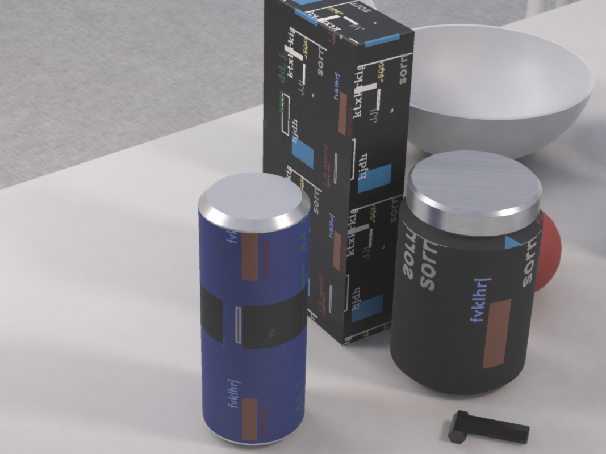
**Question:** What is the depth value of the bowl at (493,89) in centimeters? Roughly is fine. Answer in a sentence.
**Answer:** Measured from the camera, the bowl at (493,89) is 102cm away.

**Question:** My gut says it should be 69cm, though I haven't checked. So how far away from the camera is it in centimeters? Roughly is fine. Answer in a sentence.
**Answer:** The range from the camera to the bowl at (493,89) is 102cm.

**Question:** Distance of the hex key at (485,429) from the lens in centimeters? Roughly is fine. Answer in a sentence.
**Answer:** The depth of the hex key at (485,429) is 69cm.

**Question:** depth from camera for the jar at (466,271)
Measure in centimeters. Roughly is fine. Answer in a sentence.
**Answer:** The camera is separated from the jar at (466,271) by 67cm.

